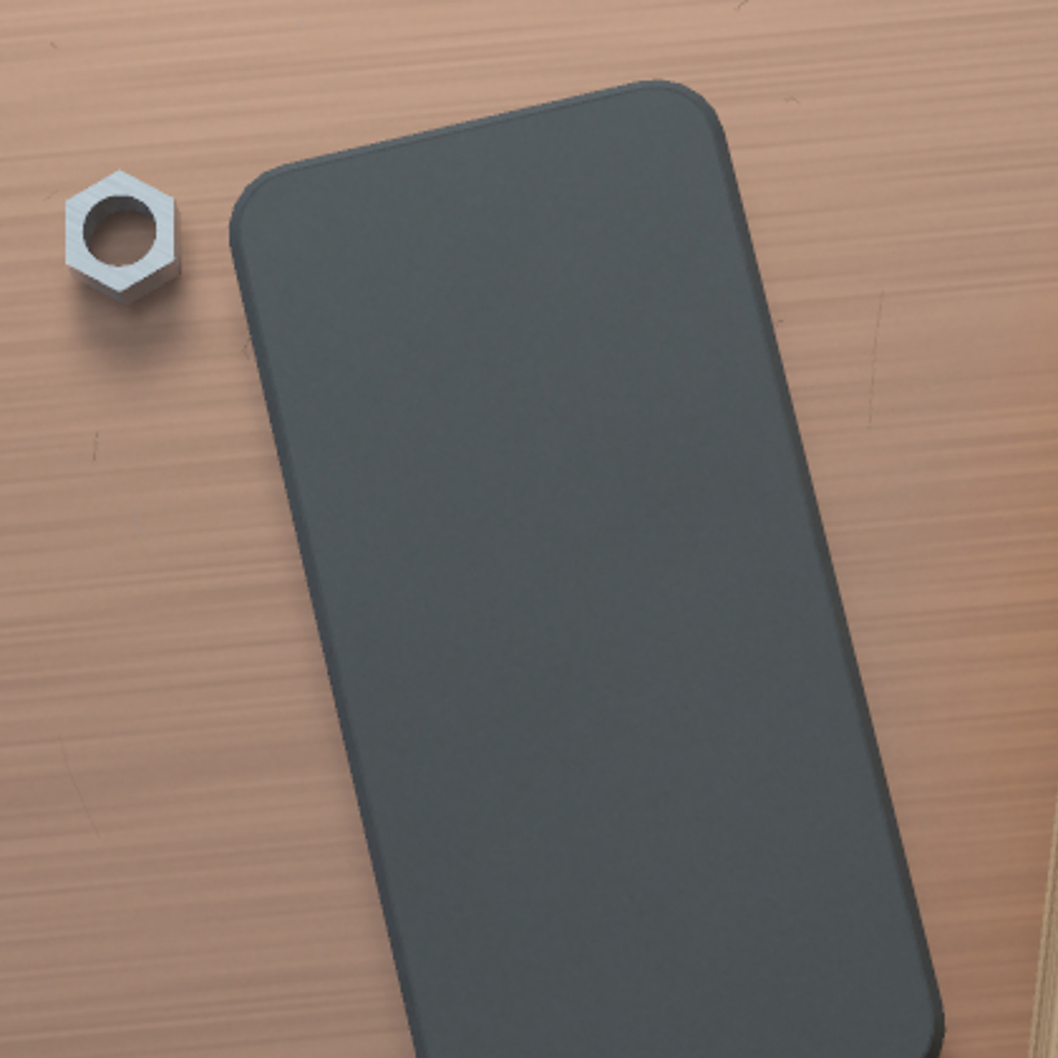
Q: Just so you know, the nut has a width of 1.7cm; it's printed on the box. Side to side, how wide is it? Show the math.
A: Actual size ≈ 1.7 cm (your figure)
No estimate is needed, so the answer is 1.7 cm.
